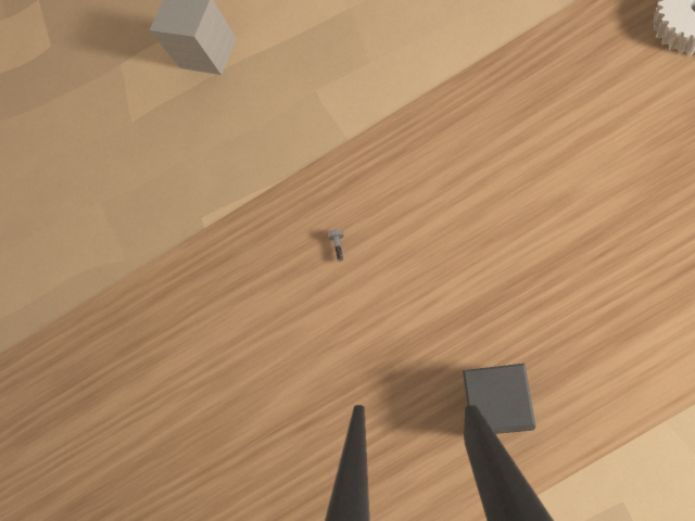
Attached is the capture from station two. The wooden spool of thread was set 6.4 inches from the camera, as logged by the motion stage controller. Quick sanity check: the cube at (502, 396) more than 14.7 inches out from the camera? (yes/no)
no
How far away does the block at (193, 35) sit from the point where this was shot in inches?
16.4
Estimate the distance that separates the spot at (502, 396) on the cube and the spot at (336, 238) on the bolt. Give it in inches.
5.3
